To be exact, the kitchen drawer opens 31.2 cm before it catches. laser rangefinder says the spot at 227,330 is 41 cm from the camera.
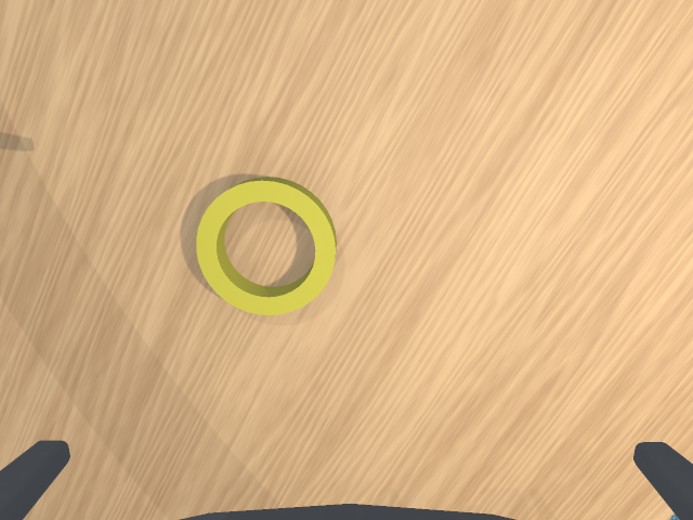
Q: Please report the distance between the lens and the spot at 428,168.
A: 36.9 cm.
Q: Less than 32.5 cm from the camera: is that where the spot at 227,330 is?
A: No.
